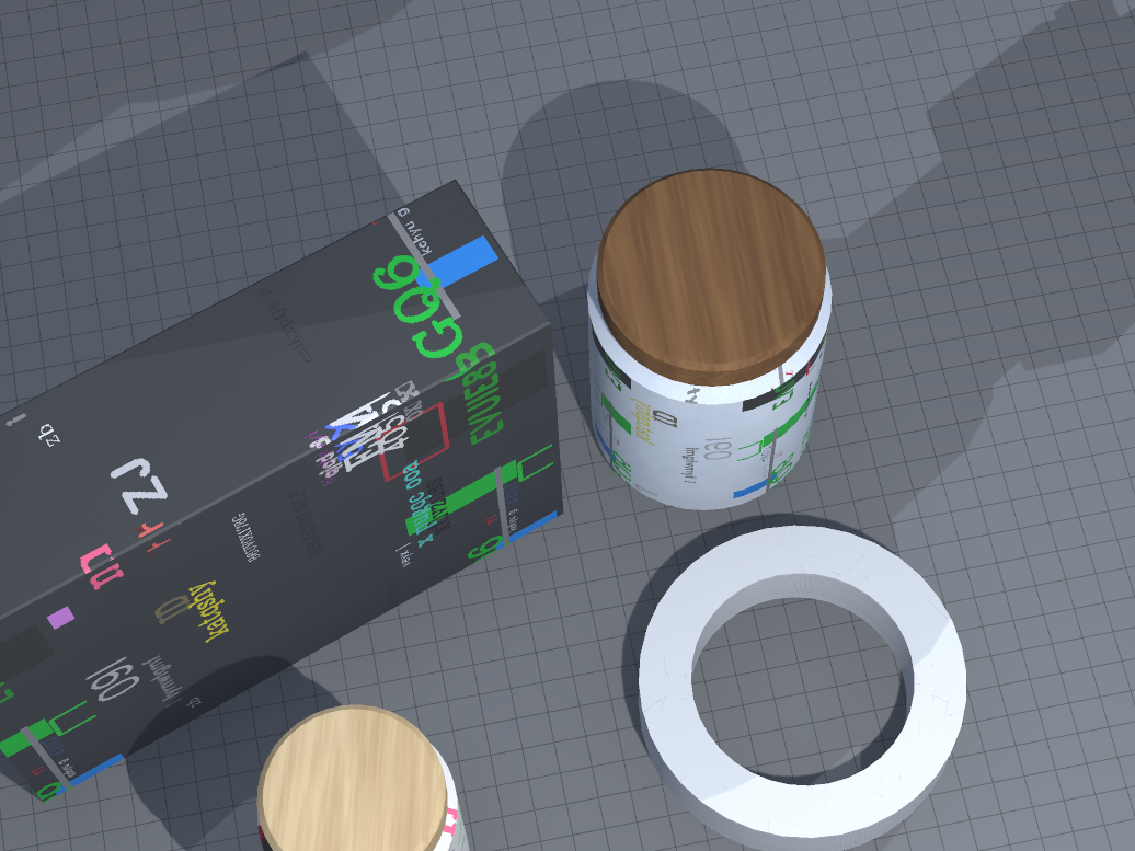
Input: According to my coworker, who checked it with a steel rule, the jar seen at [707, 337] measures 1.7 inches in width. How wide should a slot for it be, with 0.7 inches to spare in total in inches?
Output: It works out to 2.4 inches.
